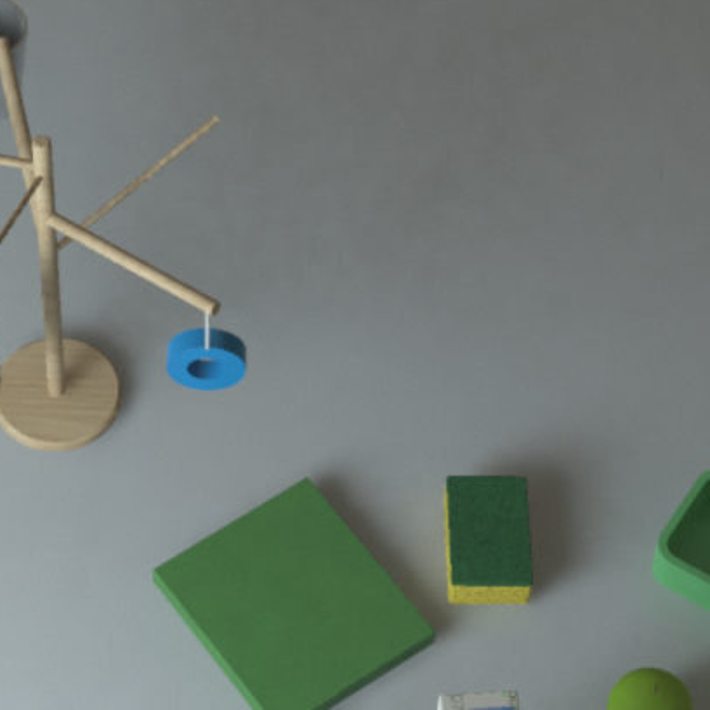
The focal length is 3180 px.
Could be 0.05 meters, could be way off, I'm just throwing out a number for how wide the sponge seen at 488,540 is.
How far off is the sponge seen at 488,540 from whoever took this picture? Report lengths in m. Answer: approximately 2.72 meters
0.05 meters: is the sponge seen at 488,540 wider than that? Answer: yes
